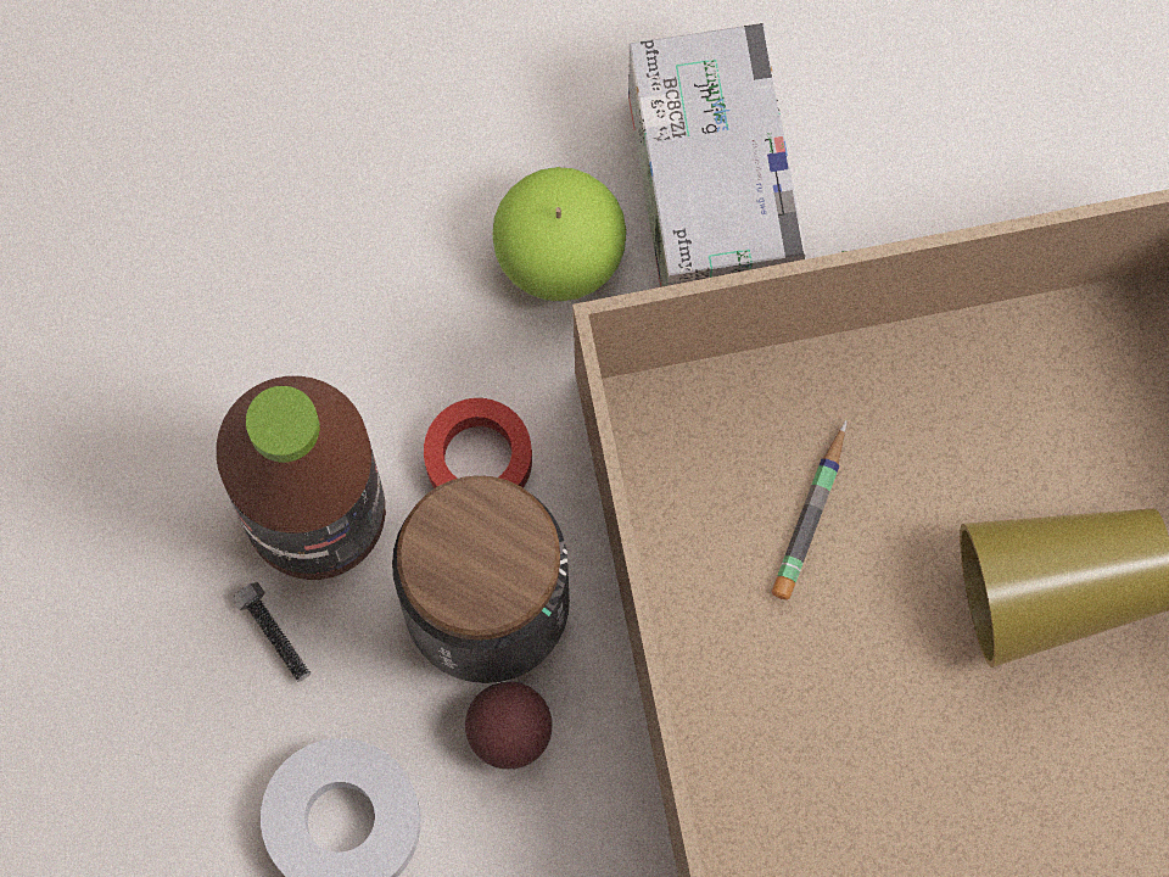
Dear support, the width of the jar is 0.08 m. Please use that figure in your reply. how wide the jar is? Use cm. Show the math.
Real span = 8.0 cm, as given
No estimate is needed, so the answer is 8.0 cm.
